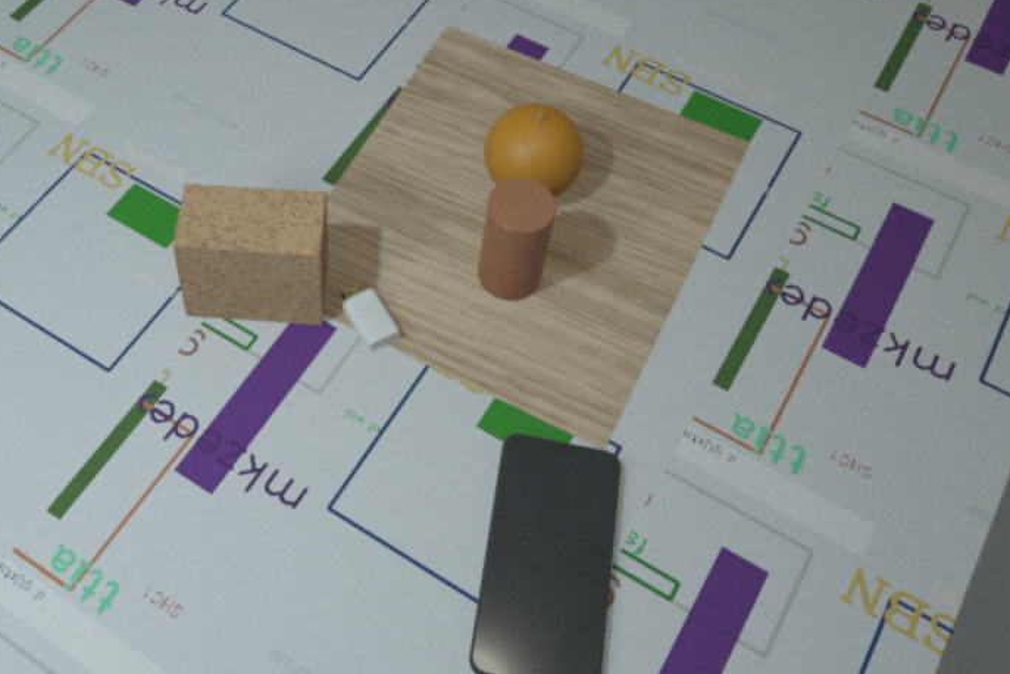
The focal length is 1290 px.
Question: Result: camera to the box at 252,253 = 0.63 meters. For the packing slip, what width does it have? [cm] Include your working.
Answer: Distance from the camera = 63.0 cm (your figure)
Endpoints: (173, 249), (327, 258)
Span in pixels = √((327 − 173)² + (258 − 249)²) = 154 px
Physical span = distance from the camera × span in pixels ÷ focal length = 63.0 × 154 ÷ 1290 = 7.5 cm
